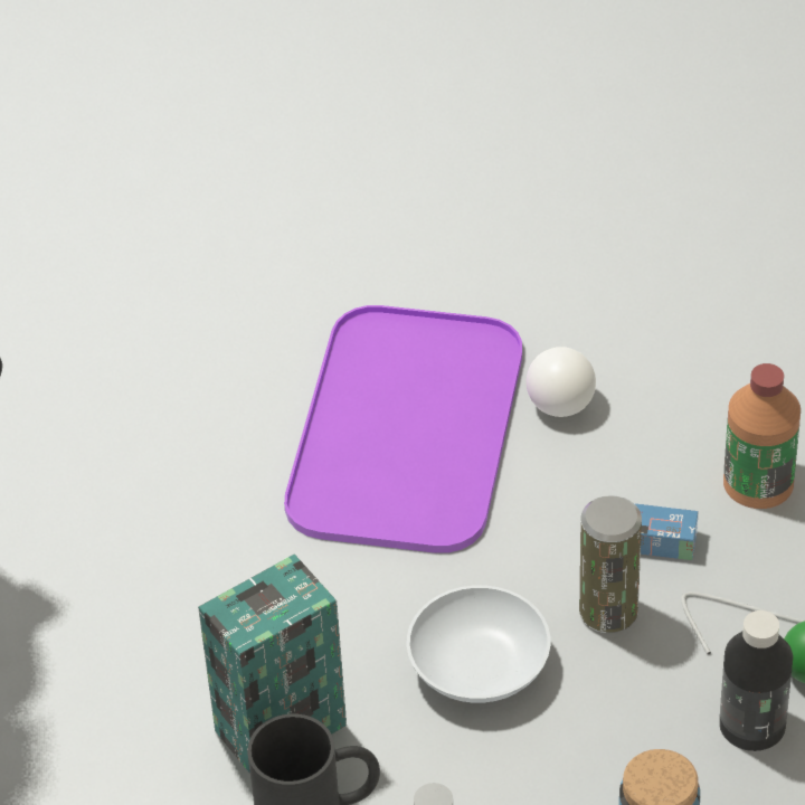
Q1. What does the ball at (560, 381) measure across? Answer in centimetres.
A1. 6

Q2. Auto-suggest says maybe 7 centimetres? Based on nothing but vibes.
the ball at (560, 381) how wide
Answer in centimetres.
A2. 6

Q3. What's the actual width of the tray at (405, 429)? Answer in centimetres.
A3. 19

